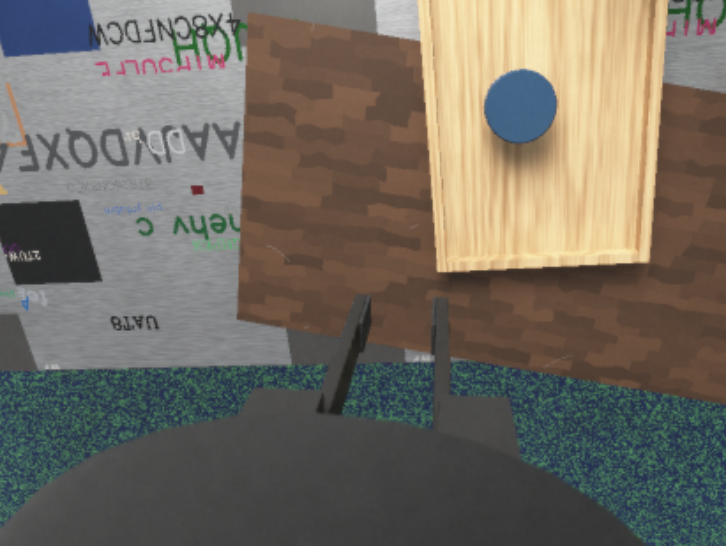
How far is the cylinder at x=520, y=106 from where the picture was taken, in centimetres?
About 31.6cm

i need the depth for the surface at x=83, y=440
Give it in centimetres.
About 159.7cm

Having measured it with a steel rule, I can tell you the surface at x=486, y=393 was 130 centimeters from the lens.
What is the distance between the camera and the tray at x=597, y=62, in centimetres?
About 31.7cm

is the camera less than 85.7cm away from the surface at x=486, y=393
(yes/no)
No

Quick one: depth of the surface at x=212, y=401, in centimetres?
About 146.3cm

